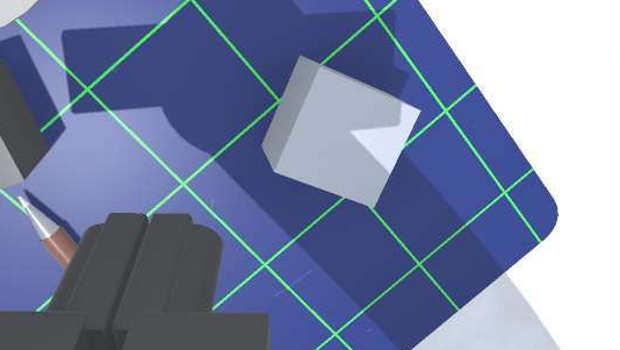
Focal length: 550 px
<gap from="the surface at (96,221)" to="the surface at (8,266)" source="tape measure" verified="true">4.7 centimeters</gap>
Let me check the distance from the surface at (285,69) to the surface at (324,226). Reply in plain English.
The straight-line distance between the surface at (285,69) and the surface at (324,226) is 8.5 centimeters.

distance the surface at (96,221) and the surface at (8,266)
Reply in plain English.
The surface at (96,221) and the surface at (8,266) are 4.7 centimeters apart.

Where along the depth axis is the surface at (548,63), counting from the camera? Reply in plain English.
Measured from the camera, the surface at (548,63) is 29.3 centimeters away.

